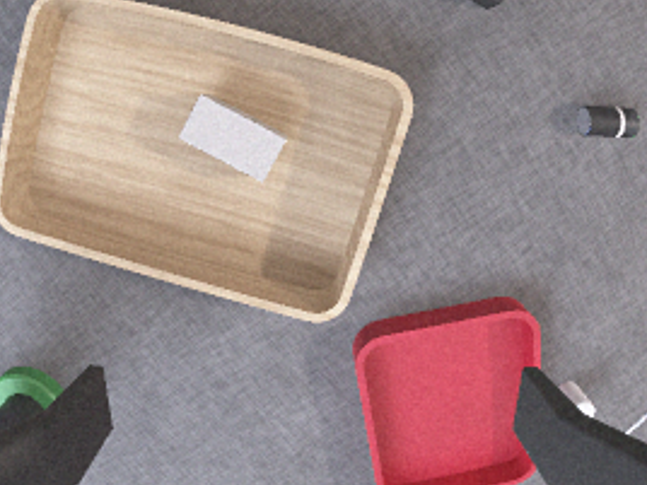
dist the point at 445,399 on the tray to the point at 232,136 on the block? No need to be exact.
31 centimeters

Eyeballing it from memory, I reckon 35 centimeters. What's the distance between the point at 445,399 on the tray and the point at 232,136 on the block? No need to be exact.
31 centimeters

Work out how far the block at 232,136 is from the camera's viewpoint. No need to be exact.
39 centimeters

